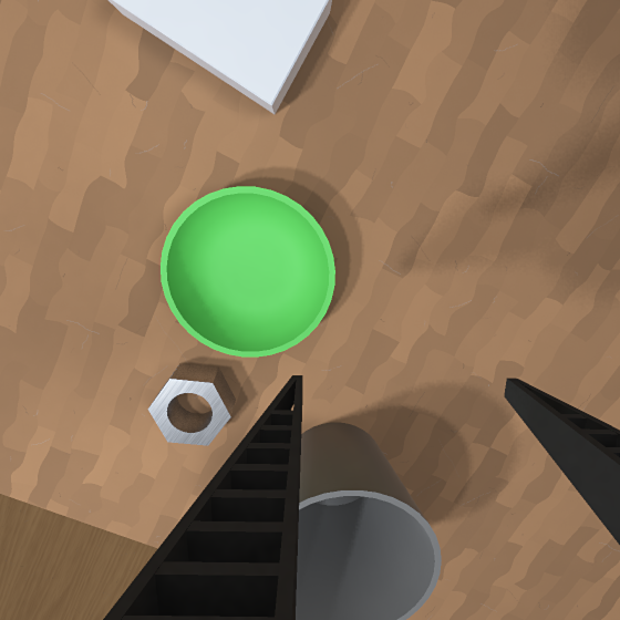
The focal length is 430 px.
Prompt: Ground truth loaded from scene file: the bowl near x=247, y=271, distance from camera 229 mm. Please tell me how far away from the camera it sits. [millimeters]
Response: The bowl near x=247, y=271 has a depth from the camera of 229 mm.

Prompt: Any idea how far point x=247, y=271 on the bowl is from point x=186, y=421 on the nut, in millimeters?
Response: Taking depth into account, point x=247, y=271 on the bowl and point x=186, y=421 on the nut are 93 mm apart.

